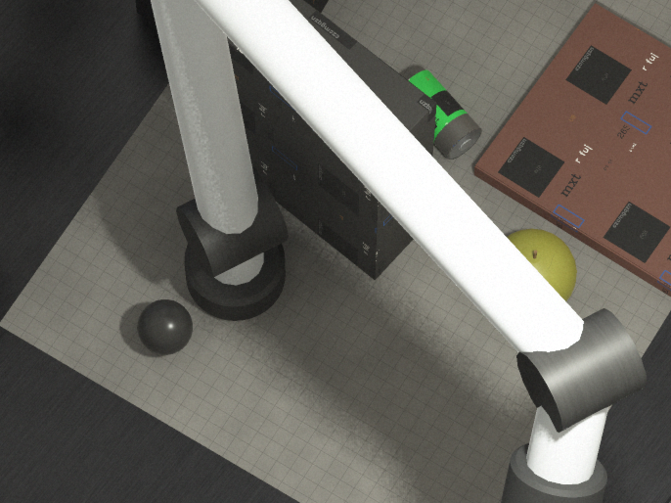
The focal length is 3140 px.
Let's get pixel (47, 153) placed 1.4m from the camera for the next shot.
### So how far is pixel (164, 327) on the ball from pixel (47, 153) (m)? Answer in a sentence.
The straight-line distance between pixel (164, 327) on the ball and pixel (47, 153) is 0.2m.

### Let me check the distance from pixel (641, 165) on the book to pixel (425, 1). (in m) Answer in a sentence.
The segment joining pixel (641, 165) on the book and pixel (425, 1) has a length of 0.2m.

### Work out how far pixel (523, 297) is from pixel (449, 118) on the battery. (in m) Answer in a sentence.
A string stretched from pixel (449, 118) on the battery to pixel (523, 297) would measure 0.4m.

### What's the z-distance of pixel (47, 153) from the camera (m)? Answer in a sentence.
The scene depth at pixel (47, 153) is 2.3m.

